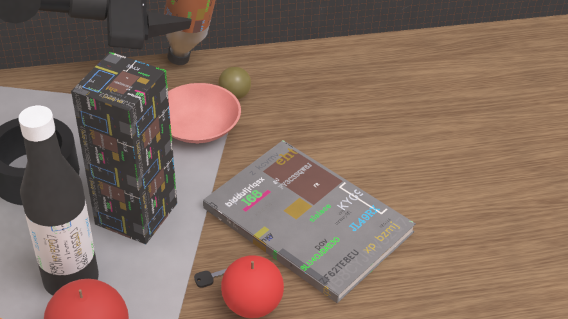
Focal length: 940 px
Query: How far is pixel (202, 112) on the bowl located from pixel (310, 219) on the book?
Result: ~23.3 centimeters
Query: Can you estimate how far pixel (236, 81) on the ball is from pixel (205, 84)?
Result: ~4 centimeters
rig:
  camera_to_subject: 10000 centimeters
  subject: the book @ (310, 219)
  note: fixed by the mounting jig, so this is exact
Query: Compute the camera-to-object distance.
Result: Roughly 105.3 centimeters. The 10000 centimeters figure must have the wrong number or unit.
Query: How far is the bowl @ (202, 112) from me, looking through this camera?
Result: ~119.4 centimeters
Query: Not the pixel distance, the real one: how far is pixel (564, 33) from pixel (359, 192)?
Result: ~46 centimeters
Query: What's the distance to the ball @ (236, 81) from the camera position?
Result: ~119.3 centimeters
